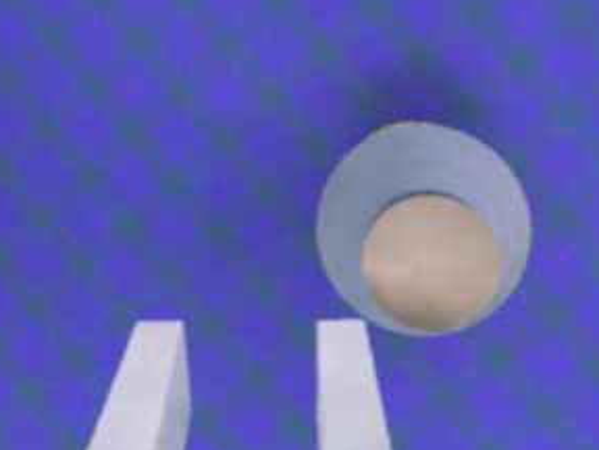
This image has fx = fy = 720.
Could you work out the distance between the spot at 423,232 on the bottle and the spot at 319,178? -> Estimated: 161 millimetres.
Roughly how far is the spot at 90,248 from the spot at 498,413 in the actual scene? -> Somewhere around 195 millimetres.
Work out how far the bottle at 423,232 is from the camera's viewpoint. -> Roughly 161 millimetres.
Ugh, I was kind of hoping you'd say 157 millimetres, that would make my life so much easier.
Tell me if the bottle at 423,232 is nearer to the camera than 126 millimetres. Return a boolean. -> False
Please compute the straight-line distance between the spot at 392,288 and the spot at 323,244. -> It's about 48 millimetres.
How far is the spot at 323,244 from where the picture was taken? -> Close to 209 millimetres.
